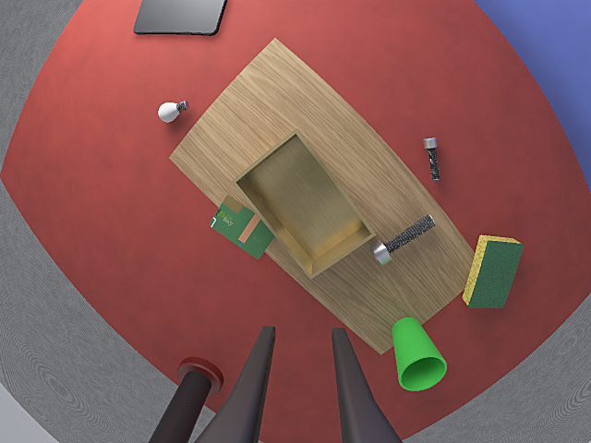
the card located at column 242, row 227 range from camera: 39.8cm
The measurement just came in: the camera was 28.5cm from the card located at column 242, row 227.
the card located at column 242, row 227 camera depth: 28.5cm
